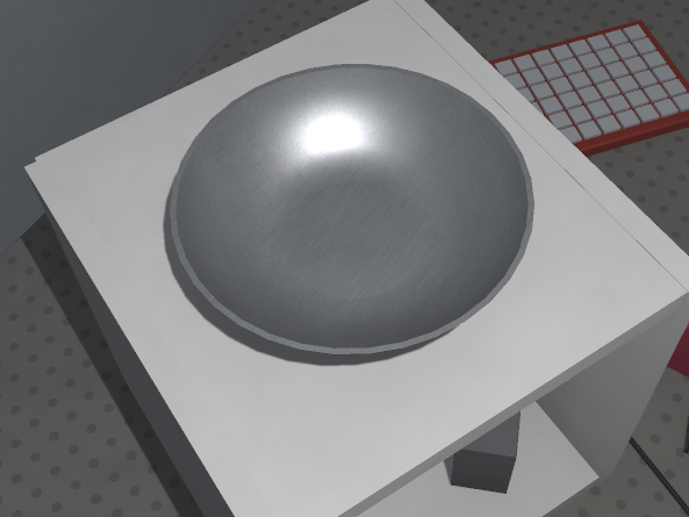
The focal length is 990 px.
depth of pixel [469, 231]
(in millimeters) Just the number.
508
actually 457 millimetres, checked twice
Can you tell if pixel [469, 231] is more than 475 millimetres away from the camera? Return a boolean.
False
